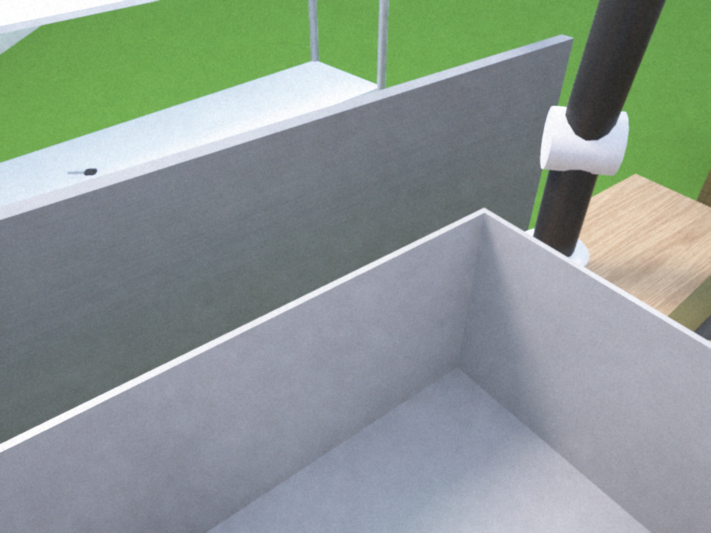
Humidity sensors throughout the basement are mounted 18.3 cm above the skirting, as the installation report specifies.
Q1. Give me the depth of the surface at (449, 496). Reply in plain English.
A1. Approximately 42 cm.

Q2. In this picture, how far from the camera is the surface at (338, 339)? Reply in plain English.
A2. Close to 37.7 cm.

